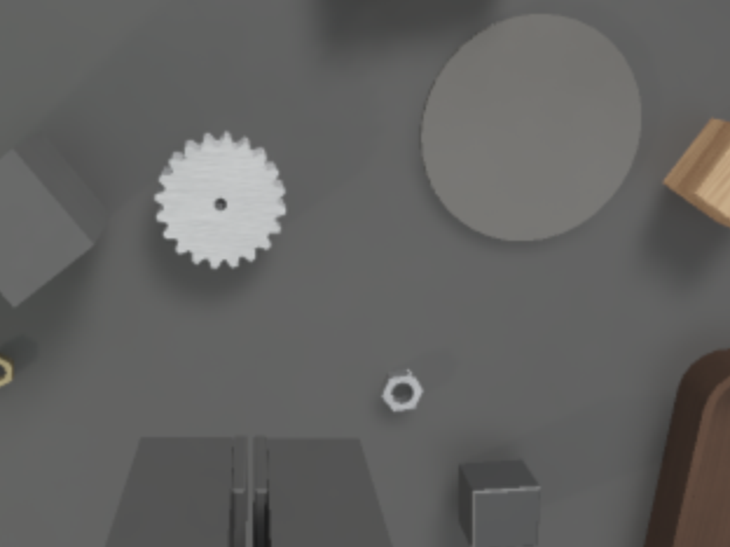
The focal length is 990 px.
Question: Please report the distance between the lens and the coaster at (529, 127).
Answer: 42.9 centimetres

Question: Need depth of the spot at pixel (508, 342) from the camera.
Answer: 45.6 centimetres

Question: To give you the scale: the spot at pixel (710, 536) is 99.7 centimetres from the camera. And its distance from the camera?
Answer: 99.7 centimetres

